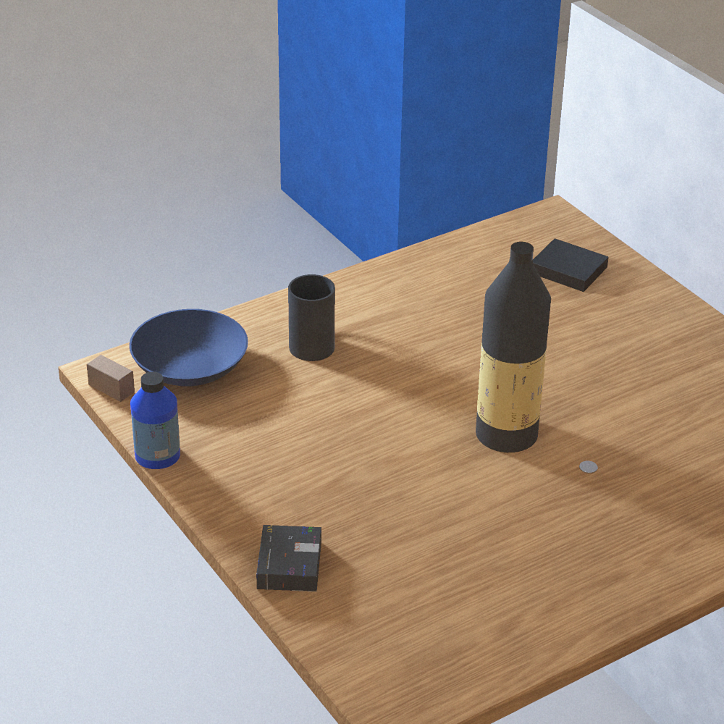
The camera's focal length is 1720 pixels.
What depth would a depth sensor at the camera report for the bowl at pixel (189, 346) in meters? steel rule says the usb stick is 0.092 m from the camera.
2.57

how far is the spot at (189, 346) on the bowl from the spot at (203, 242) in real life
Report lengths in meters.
1.97

